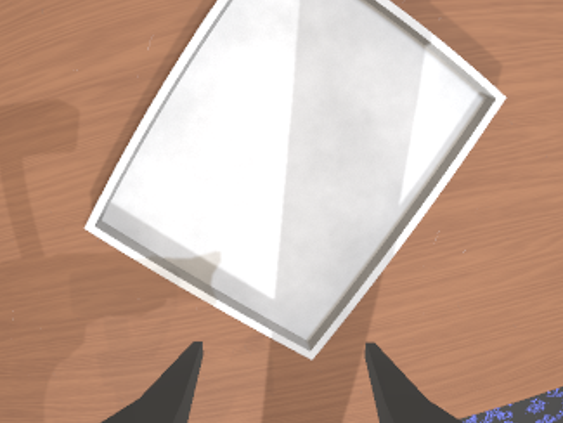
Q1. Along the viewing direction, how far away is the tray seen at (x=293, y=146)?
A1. 33.9 cm

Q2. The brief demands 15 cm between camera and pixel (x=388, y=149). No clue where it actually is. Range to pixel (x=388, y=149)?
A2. 34.2 cm

